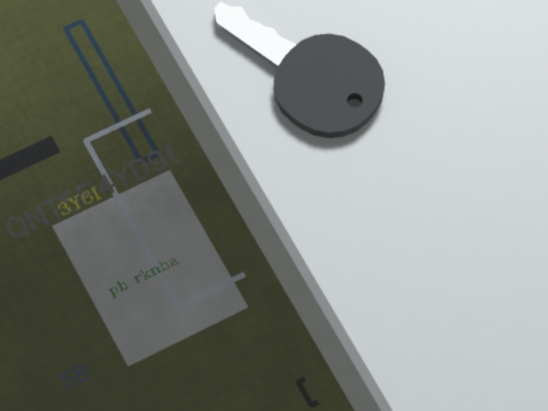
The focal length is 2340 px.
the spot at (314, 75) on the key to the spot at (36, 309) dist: 919 mm
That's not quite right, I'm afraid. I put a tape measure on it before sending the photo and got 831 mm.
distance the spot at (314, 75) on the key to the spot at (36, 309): 831 mm
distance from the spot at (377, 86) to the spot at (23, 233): 852 mm
